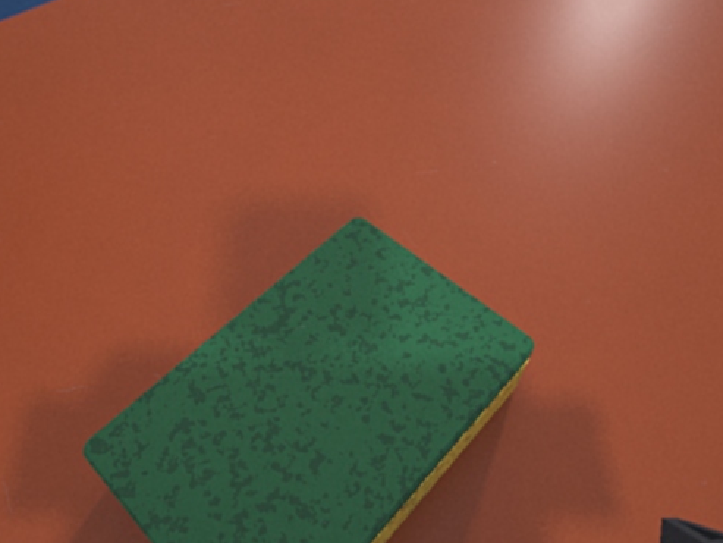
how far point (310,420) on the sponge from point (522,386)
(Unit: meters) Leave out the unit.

0.076

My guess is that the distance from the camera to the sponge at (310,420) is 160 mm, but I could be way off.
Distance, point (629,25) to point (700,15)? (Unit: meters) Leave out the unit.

0.038

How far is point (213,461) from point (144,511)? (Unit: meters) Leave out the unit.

0.02

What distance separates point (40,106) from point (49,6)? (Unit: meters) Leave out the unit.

0.085

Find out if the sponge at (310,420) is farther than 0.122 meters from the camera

yep

